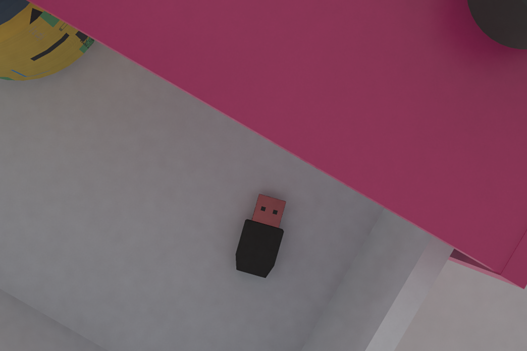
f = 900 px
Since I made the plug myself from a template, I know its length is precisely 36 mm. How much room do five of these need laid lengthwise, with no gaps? 180 mm
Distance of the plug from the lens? Approximately 412 mm
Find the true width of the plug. Approximately 18 mm
